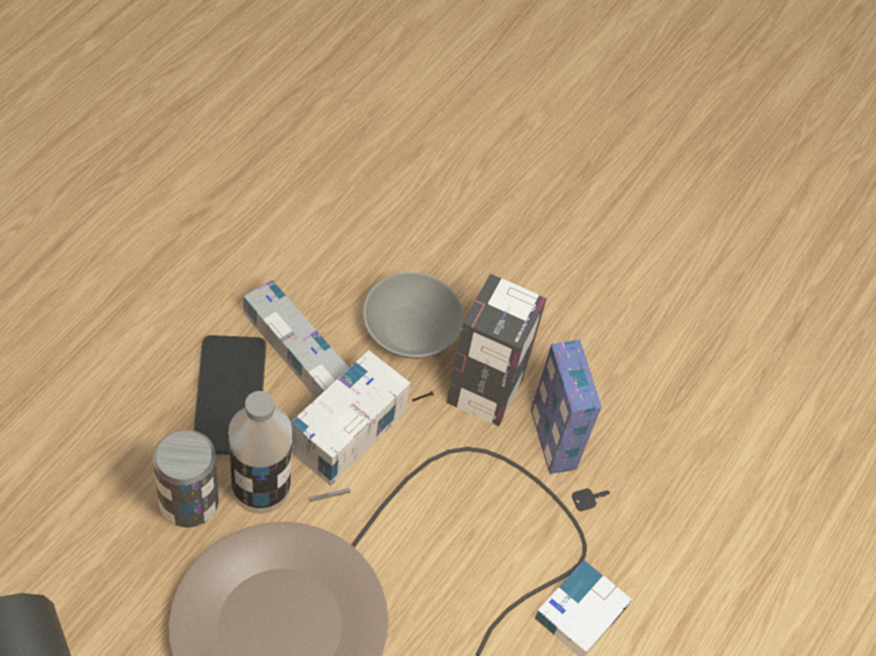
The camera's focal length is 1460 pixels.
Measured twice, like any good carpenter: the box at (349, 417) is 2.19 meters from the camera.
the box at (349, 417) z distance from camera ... 2.19 meters
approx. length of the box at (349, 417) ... 0.2 meters
